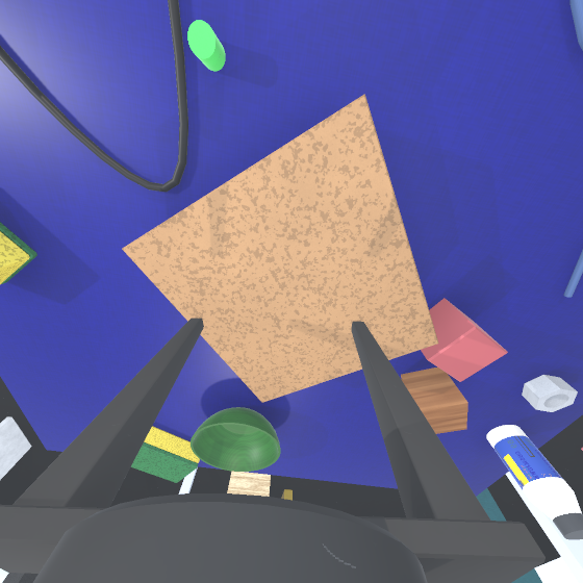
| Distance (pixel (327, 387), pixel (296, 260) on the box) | 21.1 cm |
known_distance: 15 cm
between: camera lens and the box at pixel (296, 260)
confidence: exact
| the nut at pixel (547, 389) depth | 27.3 cm |
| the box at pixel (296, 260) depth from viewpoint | 15 cm |
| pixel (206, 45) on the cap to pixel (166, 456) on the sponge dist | 45.6 cm |
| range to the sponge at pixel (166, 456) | 33.9 cm |
